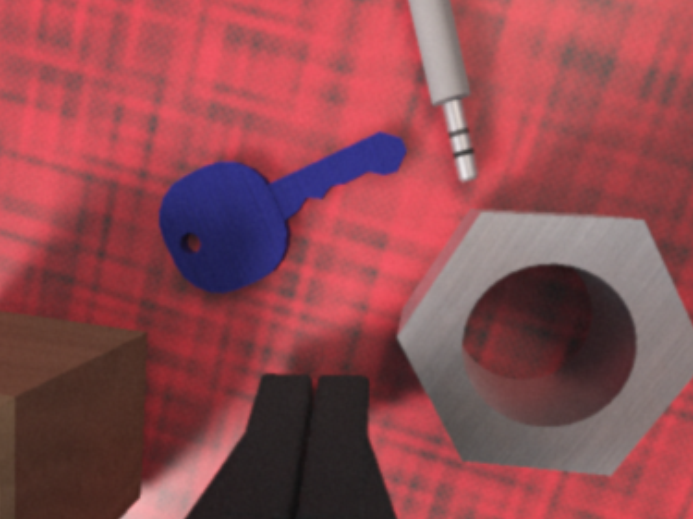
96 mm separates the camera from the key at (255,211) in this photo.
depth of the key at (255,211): 96 mm
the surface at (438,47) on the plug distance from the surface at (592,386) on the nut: 61 mm
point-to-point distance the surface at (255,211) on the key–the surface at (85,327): 42 mm
